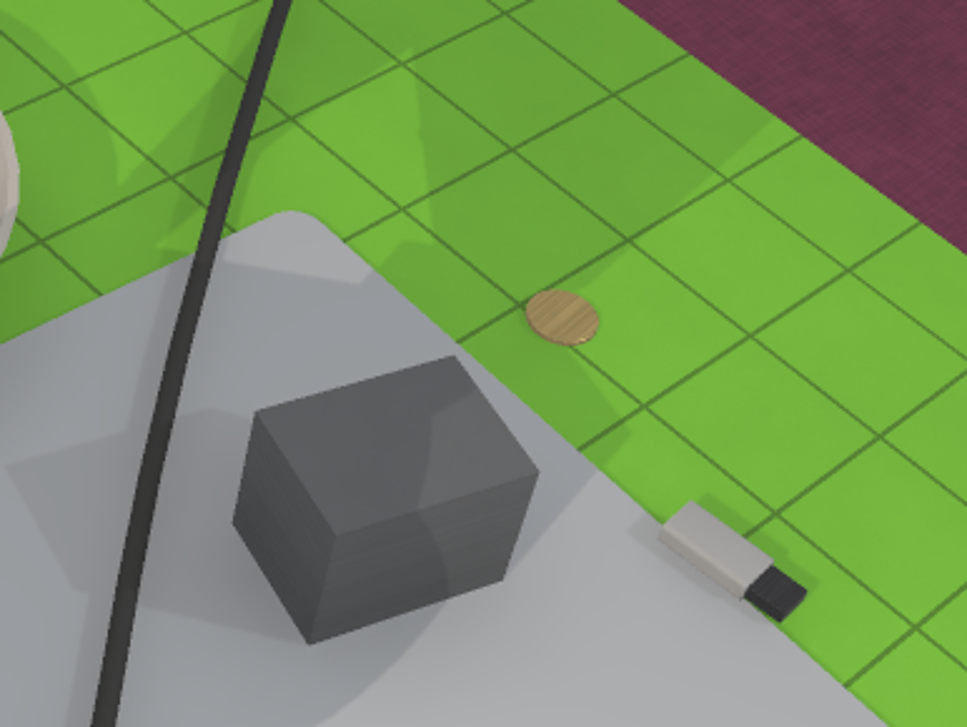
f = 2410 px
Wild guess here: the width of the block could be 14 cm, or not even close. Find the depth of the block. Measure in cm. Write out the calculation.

Physical size ≈ 7.6 cm
Edges: (244, 541), (522, 446)
Apparent size = sqrt((522 - 244)^2 + (541 - 446)^2) = 294 px
Depth = focal length * physical size / apparent size = 2410 * 7.6 / 294 = 62.3 cm
